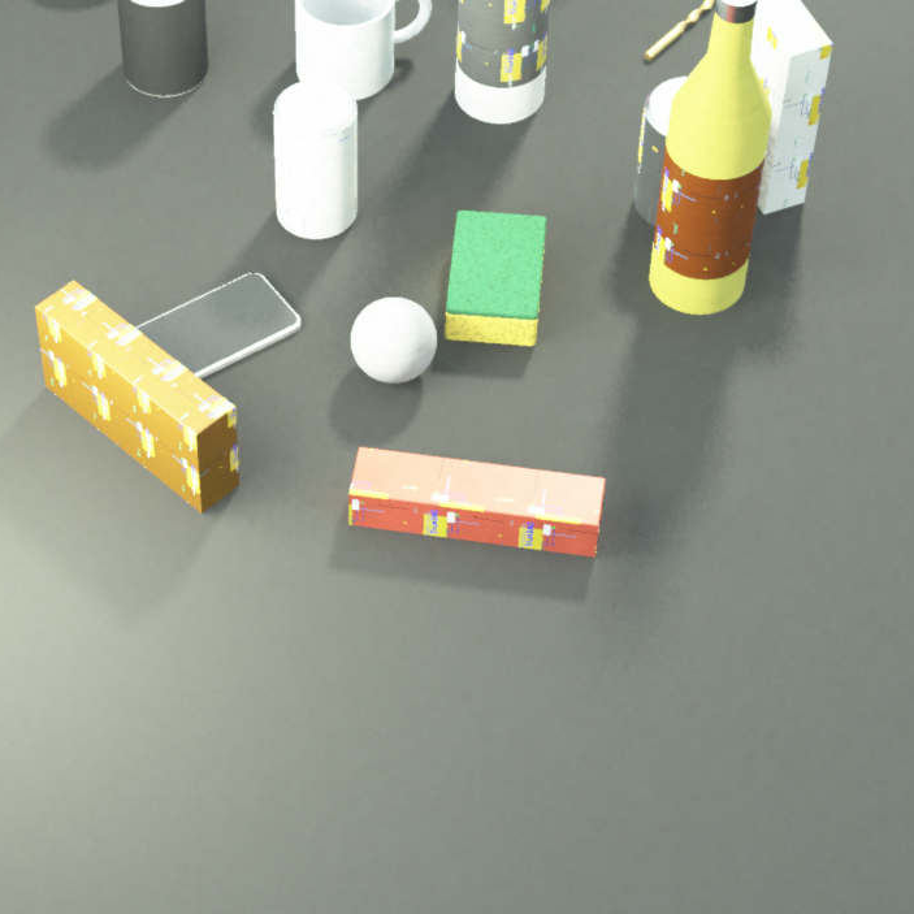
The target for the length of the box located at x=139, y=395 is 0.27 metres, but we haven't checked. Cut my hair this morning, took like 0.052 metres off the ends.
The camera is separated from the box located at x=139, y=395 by 2.04 metres.
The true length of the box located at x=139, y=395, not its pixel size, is 0.2 metres.
